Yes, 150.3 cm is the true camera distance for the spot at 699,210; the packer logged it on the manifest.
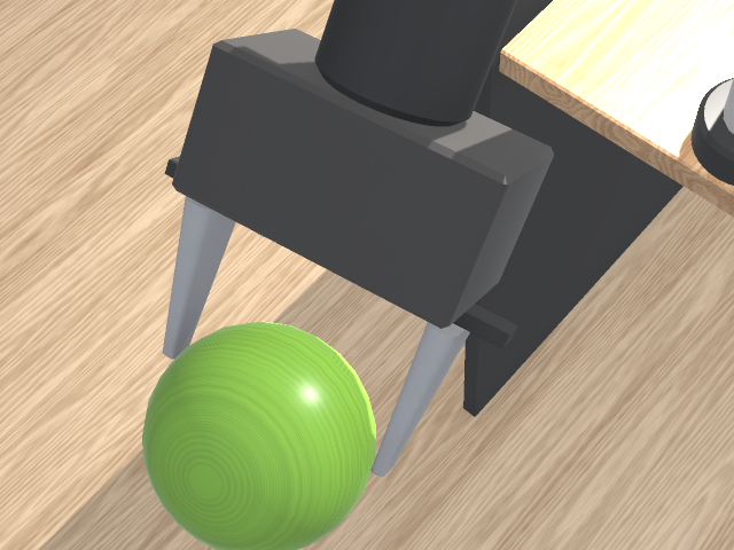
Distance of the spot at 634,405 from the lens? 137.4 cm
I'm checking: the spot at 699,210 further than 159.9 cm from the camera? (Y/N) N
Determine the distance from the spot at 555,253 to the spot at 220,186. 95.9 cm
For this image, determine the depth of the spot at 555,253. 124.1 cm
